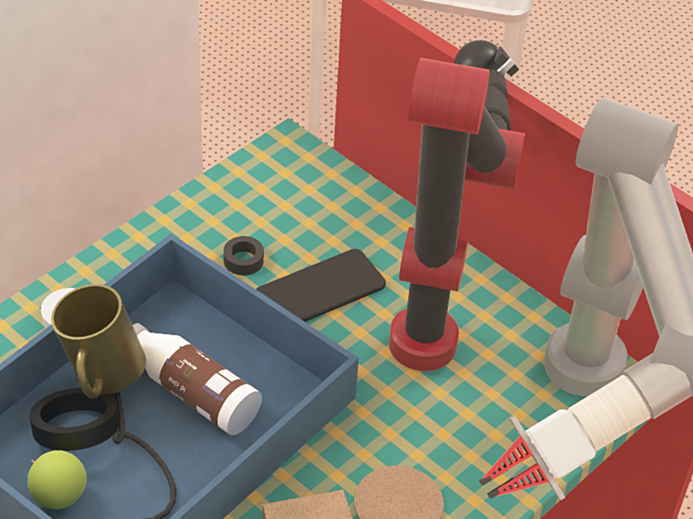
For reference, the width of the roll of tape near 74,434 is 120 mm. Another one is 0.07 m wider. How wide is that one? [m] That comes to 0.19 m.
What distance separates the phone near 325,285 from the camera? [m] 2.54 m from the camera.
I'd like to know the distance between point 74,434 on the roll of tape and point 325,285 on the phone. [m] Straight line: 0.49 m.
